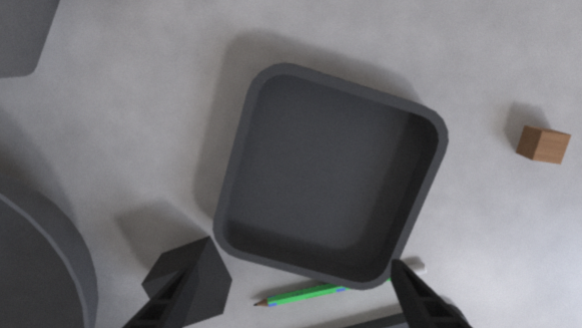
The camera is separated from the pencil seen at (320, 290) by 30.7 centimetres.
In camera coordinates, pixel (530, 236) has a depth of 30.1 centimetres.
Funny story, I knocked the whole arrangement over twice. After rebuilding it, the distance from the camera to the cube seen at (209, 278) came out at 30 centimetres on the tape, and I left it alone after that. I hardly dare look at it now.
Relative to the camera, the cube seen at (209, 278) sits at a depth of 30 centimetres.
